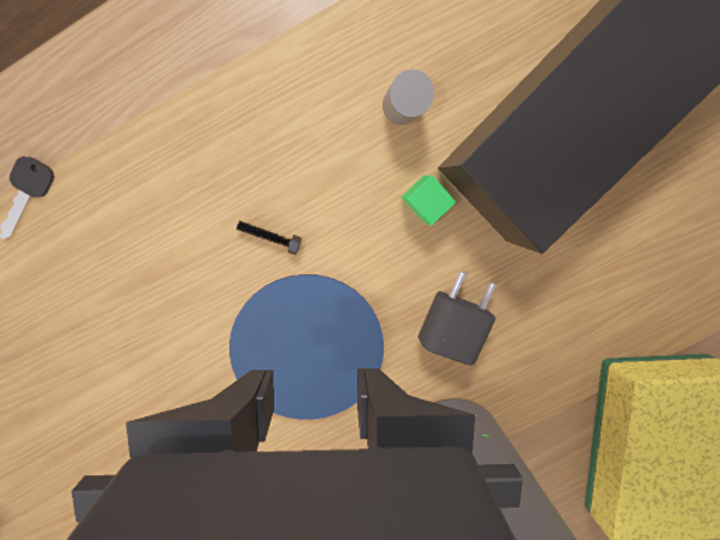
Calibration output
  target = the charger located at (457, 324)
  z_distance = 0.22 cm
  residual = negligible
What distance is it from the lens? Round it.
I think there's been a mix-up: it looks like 0.22 m, not 0.22 cm.

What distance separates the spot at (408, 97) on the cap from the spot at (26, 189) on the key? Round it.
0.2 m

